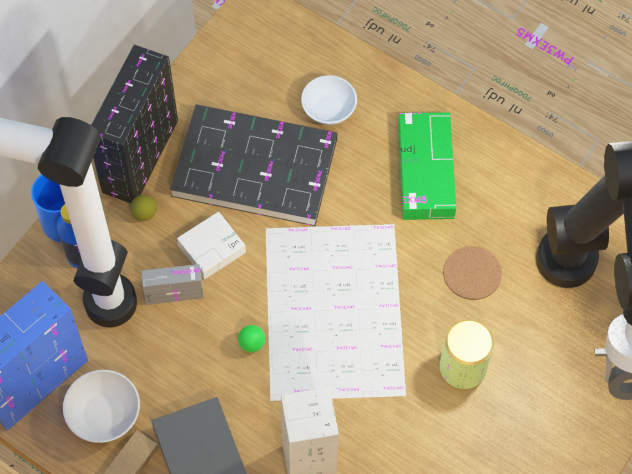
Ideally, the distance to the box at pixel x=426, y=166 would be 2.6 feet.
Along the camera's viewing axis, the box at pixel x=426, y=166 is 8.4 feet out.
